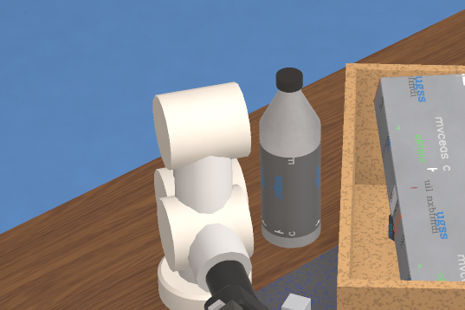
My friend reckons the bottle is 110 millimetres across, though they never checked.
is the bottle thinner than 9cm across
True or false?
true

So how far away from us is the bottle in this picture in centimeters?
269cm

